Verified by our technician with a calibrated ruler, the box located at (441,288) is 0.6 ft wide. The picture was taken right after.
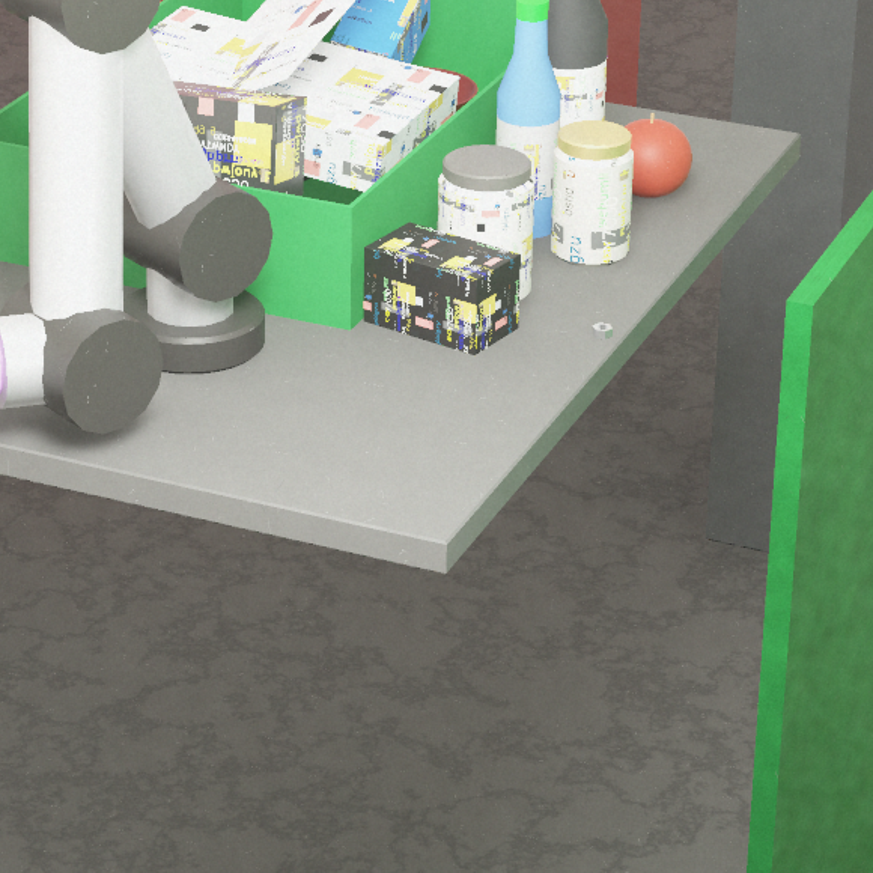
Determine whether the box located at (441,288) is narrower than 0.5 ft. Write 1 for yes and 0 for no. 0
